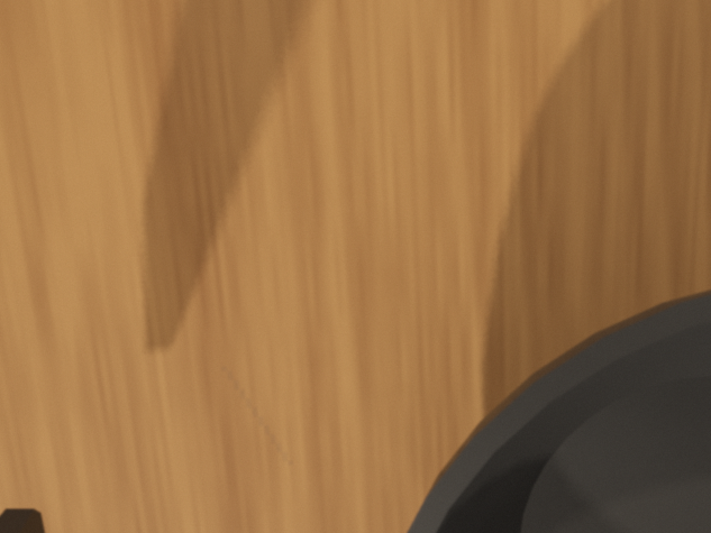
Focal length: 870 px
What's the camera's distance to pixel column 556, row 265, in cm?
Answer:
12
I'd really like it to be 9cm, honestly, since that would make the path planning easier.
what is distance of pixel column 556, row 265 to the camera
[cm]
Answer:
12
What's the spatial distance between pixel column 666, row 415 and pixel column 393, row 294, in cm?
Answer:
4
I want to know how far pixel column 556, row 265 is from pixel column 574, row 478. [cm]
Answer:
3
